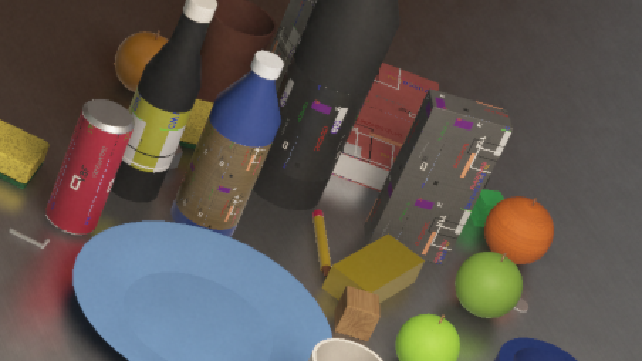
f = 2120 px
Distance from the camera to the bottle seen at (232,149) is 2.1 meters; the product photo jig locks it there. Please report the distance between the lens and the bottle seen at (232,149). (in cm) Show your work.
Depth: about 210.0 cm (as stated)
No estimate is needed, so the answer is 210.0 cm.
